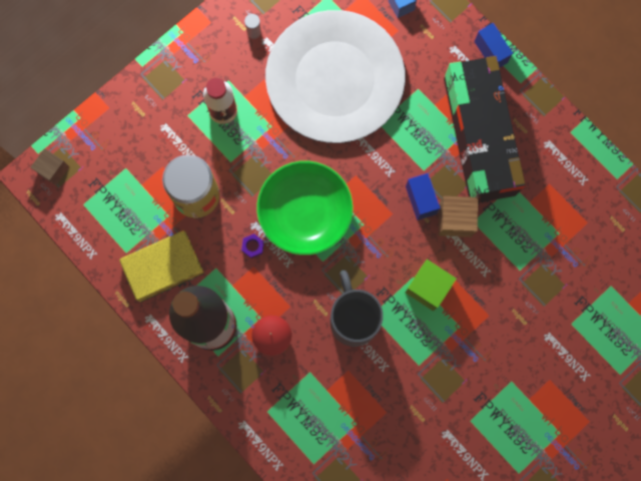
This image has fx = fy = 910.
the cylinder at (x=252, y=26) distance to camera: 145.9 cm
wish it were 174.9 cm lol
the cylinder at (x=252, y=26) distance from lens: 145.9 cm
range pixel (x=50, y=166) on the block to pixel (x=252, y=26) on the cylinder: 38.9 cm
